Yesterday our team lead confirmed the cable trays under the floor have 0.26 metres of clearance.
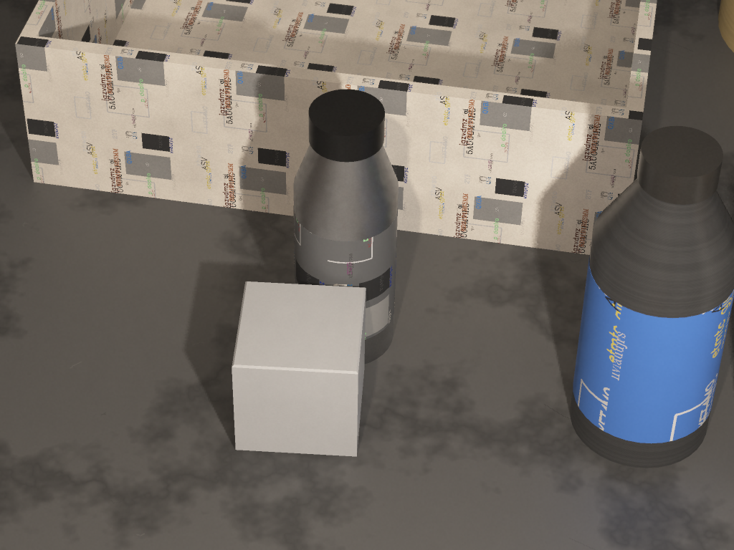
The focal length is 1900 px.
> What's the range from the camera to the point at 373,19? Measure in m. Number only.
0.995
